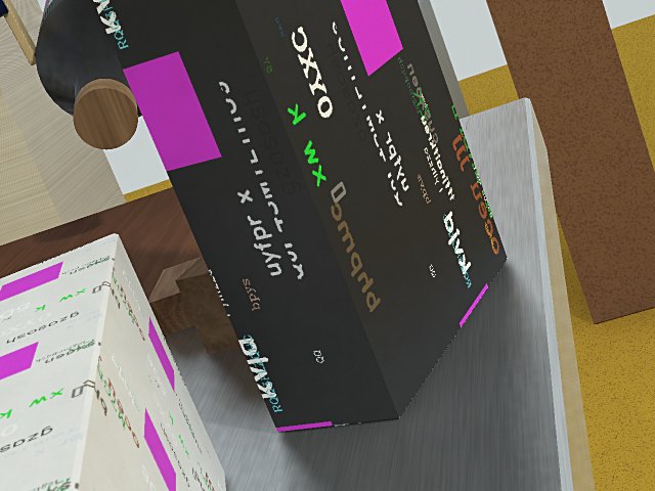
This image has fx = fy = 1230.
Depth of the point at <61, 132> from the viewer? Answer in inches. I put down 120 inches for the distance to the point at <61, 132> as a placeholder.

89.7 inches

